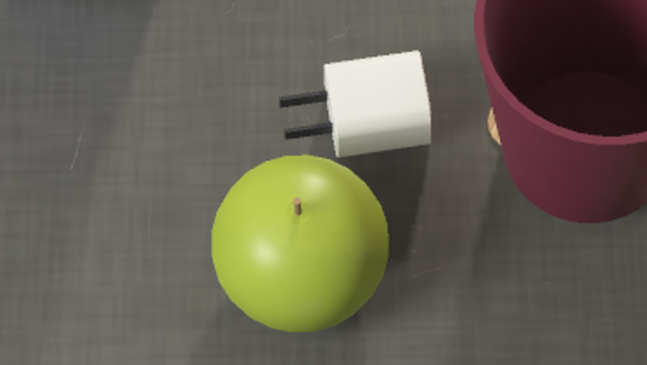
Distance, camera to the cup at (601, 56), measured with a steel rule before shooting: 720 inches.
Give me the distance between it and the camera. About 40.8 inches, going by the photo. Is 720 inches a typo?
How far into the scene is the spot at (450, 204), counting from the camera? about 40.7 inches
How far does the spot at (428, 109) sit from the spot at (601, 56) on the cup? about 2.7 inches
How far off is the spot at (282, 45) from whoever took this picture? about 41.7 inches
